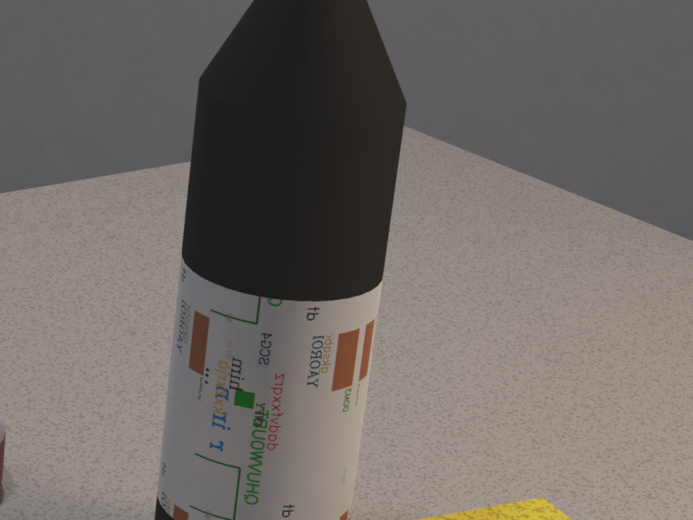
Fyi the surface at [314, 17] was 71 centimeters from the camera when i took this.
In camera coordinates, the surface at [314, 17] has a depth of 71 centimeters.
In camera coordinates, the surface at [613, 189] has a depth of 300.7 centimeters.
